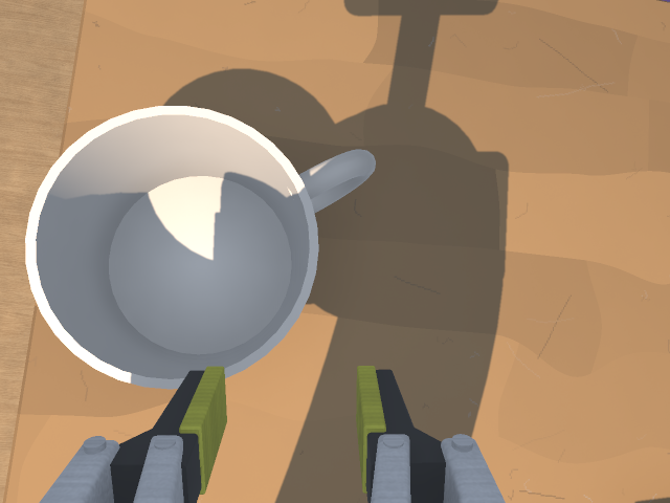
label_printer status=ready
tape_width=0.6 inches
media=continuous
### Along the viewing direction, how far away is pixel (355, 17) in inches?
About 11.5 inches.

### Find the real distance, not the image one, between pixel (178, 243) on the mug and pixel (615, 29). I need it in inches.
About 10.3 inches.

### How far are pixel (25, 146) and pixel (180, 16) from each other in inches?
About 38.4 inches.

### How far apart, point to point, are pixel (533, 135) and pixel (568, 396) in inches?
About 5.4 inches.

